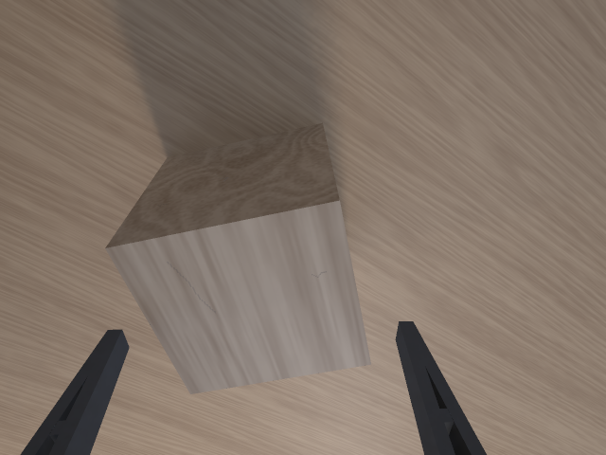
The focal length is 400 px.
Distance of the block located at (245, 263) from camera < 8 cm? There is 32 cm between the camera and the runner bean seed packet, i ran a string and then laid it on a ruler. No
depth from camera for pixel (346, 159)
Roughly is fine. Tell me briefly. Close to 15 cm.
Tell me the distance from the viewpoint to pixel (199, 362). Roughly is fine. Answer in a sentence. That's 12 cm.
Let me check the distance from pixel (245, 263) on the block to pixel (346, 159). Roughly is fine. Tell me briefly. Roughly 7 cm in a straight line.
